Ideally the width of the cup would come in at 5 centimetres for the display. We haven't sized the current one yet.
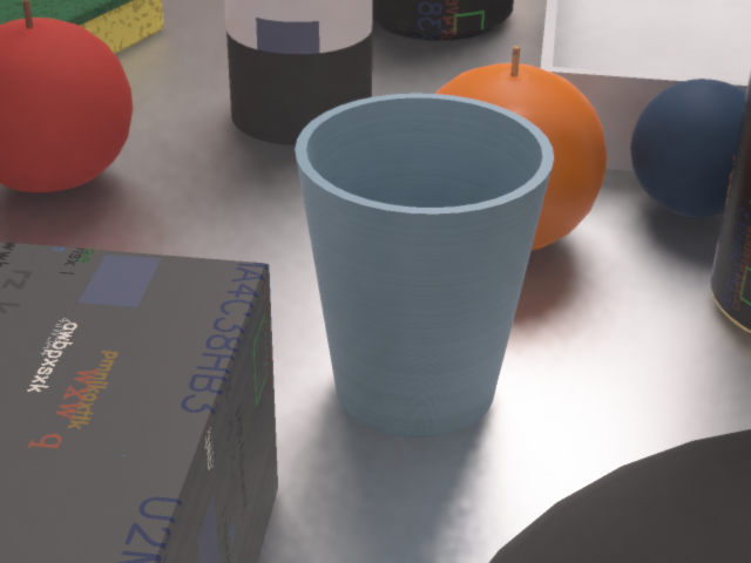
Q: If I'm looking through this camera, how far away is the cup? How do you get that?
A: Real size ~ 5.9 cm
Opposite edges: (310, 236), (519, 289)
Size in the image = sqrt((519 - 310)**2 + (289 - 236)**2) = 216 px
Focal length ~ 1260 px
Distance from the camera = focal length * real size / size in the image = 1260 * 5.9 / 216 = 34.4 cm
